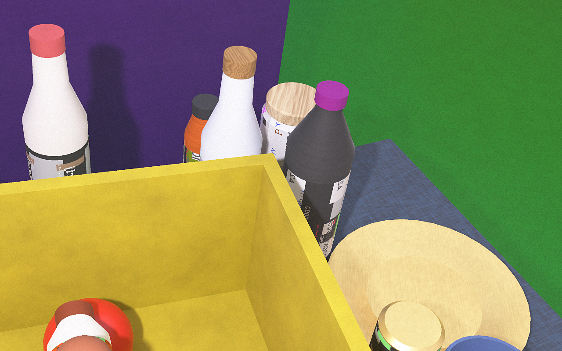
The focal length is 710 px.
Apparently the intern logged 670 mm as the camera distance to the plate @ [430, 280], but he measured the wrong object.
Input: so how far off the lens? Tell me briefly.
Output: Depth: 769 mm.
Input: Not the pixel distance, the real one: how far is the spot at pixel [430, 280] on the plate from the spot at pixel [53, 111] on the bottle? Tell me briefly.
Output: Roughly 426 mm in a straight line.
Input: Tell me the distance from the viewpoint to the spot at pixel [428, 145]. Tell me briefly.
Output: Roughly 2229 mm from the viewpoint.
